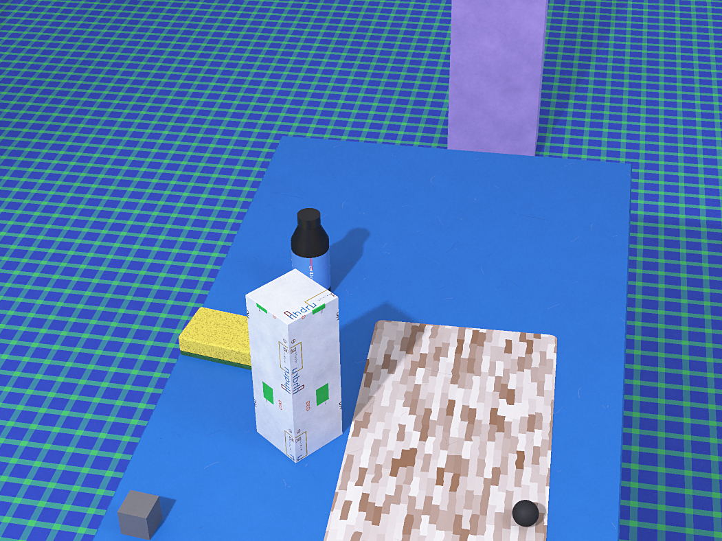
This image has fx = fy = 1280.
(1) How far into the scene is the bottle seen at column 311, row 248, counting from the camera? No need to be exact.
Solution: roughly 5 ft
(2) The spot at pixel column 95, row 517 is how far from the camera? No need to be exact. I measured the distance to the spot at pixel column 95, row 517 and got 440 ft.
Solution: Roughly 7 ft. The 440 ft figure must have the wrong number or unit.
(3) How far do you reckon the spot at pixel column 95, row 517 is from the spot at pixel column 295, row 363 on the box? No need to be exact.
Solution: roughly 3 ft
